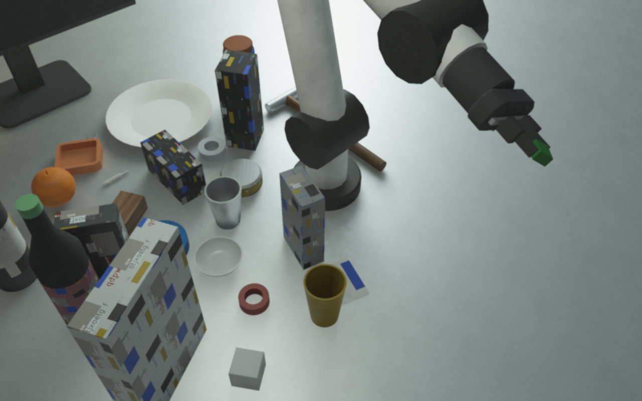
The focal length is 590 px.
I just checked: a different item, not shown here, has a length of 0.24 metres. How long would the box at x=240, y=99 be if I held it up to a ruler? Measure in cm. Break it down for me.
Distance ≈ 123.0 cm
Opposite edges: (235, 51), (243, 148)
Size in pixels = sqrt((243 - 235)^2 + (148 - 51)^2) = 97 px
Real size = distance * size in pixels / focal length = 123.0 * 97 / 590 = 20.2 cm
